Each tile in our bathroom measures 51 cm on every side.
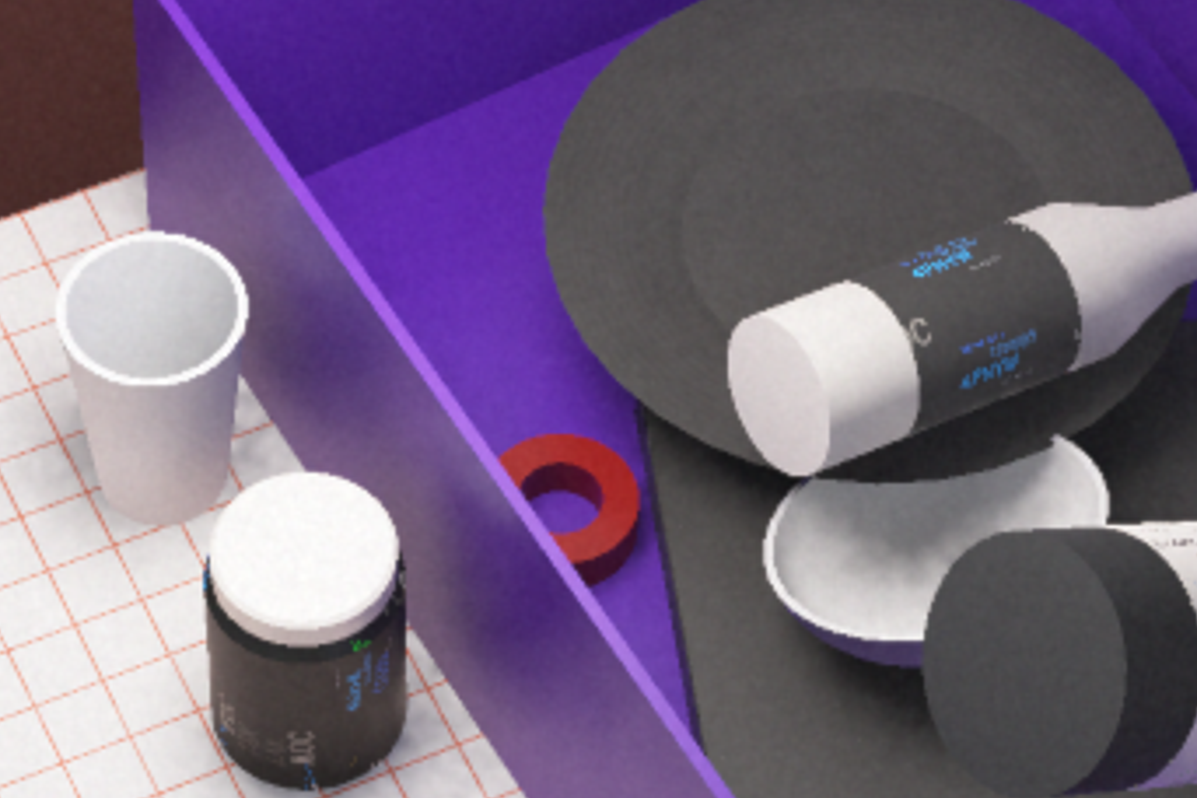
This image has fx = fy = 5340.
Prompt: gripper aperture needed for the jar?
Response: Roughly 7 cm.

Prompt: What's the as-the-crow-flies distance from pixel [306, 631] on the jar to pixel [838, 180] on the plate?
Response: Roughly 31 cm.

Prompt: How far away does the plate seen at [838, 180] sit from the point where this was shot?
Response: Roughly 204 cm.

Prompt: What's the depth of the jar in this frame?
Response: Roughly 185 cm.

